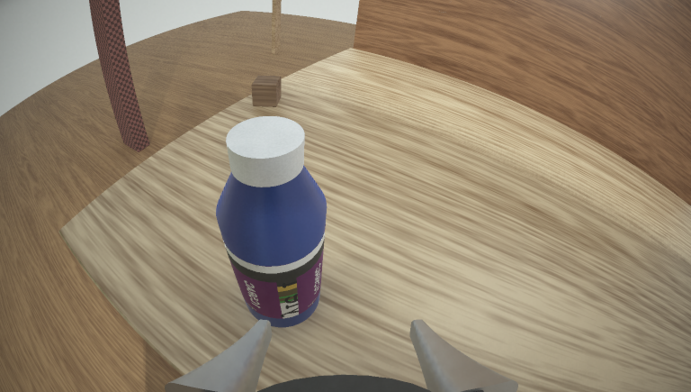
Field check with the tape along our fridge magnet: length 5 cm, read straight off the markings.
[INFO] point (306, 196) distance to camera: 12 cm
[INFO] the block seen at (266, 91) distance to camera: 36 cm
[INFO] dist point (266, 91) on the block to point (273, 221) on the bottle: 29 cm
